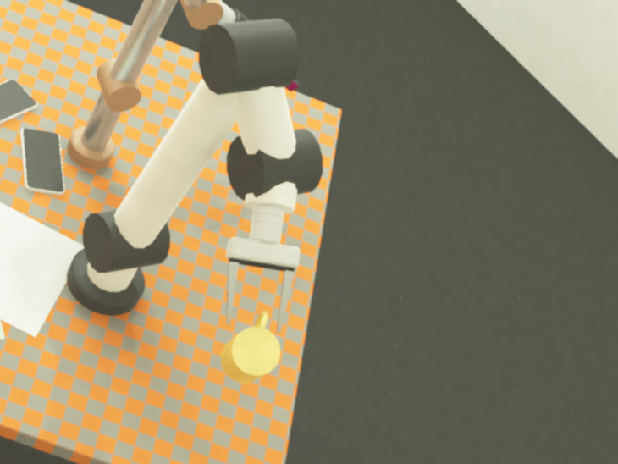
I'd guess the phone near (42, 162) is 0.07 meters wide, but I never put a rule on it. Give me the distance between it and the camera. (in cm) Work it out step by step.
Real span ≈ 7.4 cm
Edge pixels: (23, 163), (61, 160)
Apparent span = √((61 - 23)² + (163 - 160)²) = 38 px
Focal length ≈ 1790 px
Distance from the camera = focal length · real span / apparent span = 1790 · 7.4 / 38 = 348.6 cm
